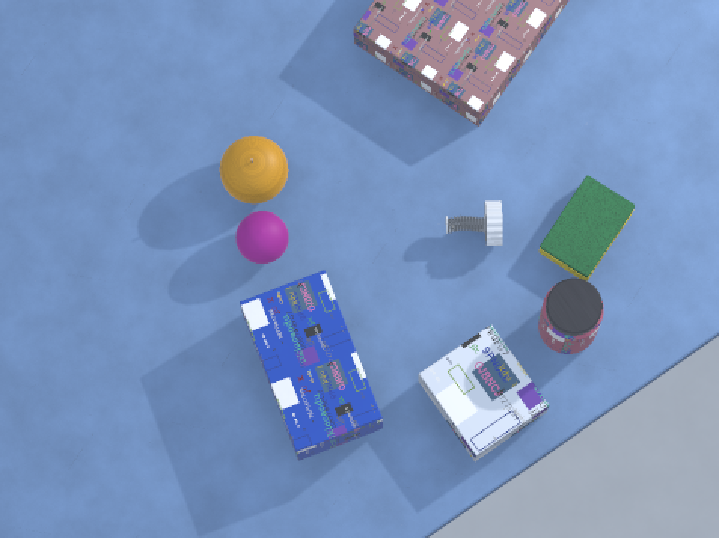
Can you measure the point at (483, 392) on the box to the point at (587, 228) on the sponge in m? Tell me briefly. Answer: Around 0.21m.
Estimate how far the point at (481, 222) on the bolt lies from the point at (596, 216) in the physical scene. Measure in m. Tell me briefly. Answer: About 0.12m apart.
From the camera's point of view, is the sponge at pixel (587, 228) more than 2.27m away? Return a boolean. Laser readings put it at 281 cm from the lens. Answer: true
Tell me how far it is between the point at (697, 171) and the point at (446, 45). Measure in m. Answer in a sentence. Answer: It comes to 0.3m.
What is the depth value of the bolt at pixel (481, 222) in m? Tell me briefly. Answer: Depth: 2.81m.
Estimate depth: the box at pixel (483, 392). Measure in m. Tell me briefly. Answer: Depth: 2.76m.
